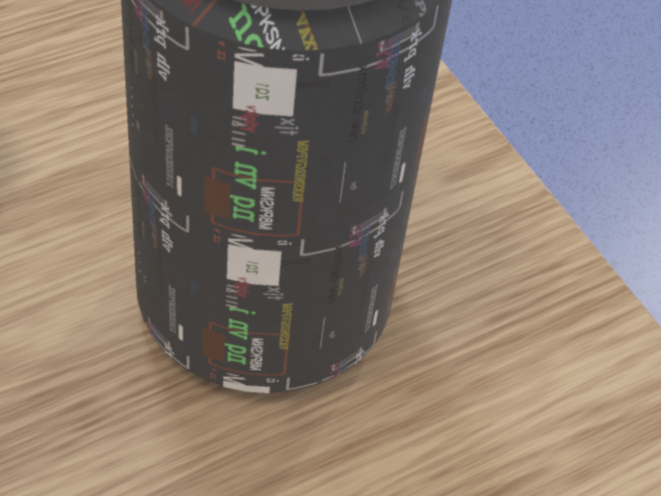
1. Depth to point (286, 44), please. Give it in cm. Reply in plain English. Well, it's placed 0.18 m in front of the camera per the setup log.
It's 18 centimetres, as stated.
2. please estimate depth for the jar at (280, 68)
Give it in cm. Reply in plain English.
It's 18.3 centimetres away.
